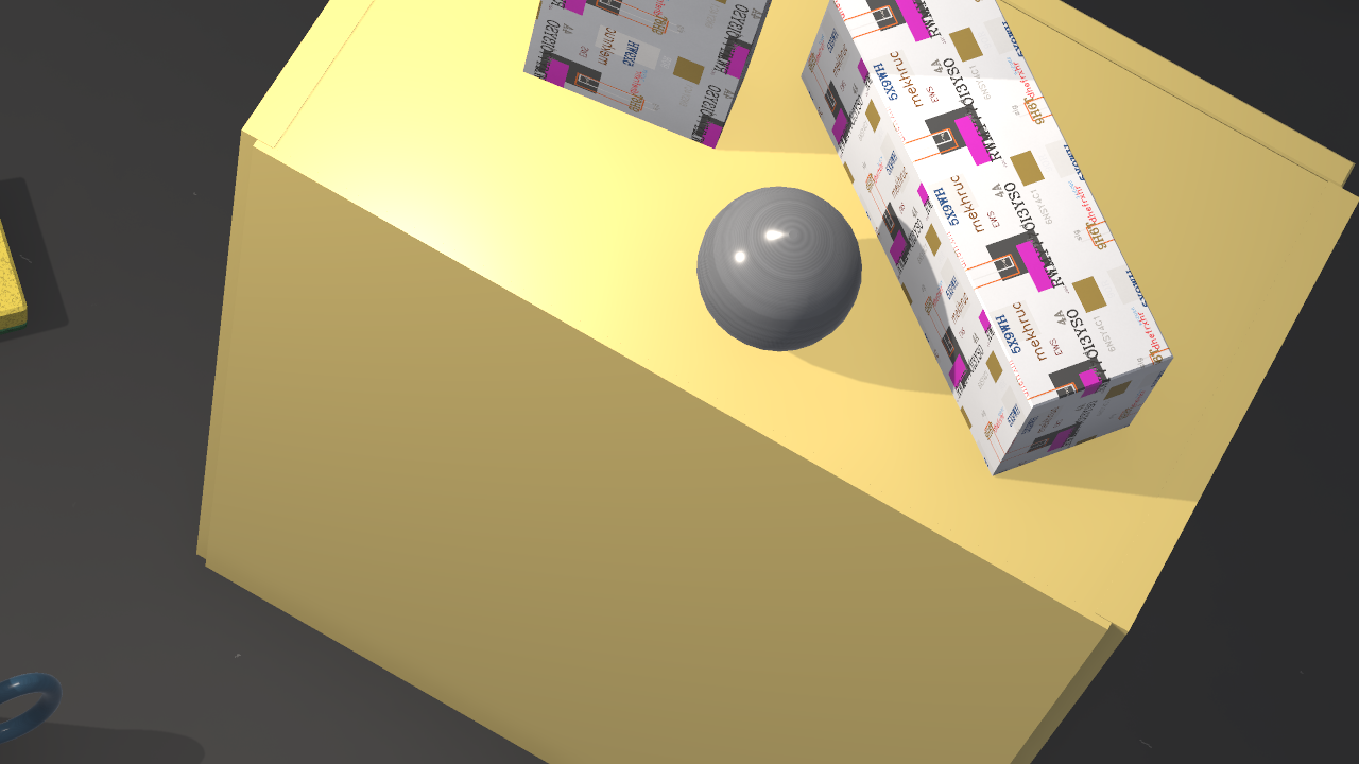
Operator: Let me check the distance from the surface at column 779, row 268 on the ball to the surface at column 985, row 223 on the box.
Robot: approximately 0.3 feet
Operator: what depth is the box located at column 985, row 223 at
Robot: approximately 5.4 feet
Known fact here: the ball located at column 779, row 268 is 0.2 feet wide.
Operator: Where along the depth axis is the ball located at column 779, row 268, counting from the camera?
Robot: approximately 5 feet
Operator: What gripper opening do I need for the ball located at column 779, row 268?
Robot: 0.2 feet
